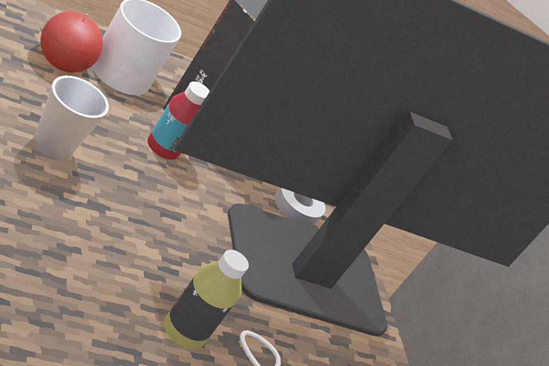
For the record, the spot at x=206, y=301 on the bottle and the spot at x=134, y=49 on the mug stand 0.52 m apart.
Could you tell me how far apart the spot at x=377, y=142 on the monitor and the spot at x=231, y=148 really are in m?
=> 0.2
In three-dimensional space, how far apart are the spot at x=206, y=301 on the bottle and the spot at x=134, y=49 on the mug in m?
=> 0.52
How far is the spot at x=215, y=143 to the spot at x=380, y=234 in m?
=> 1.88
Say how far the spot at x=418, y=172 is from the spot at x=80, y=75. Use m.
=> 0.58
